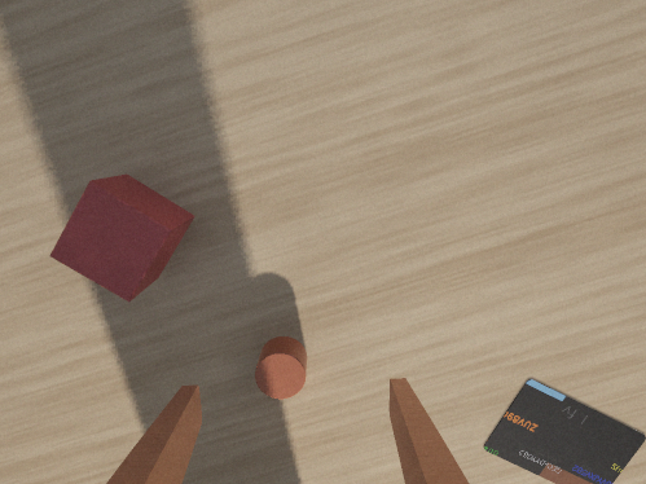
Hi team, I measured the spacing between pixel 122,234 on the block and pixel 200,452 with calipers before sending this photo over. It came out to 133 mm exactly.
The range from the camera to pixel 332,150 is 214 mm.
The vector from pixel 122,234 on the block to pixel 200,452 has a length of 133 mm.
